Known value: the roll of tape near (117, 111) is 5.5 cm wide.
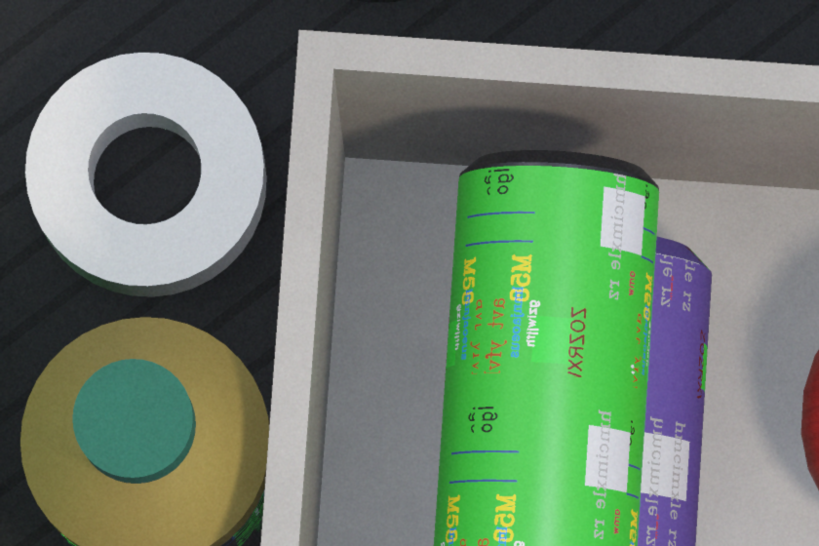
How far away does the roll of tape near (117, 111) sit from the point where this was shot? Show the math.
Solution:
Physical size = 5.5 cm (your figure)
Edges: (41, 227), (253, 121)
Apparent size = √((253 - 41)² + (227 - 121)²) = 237 px
Focal length ≈ 4140 px
Depth = focal length · physical size / apparent size = 4140 · 5.5 / 237 = 96.1 cm
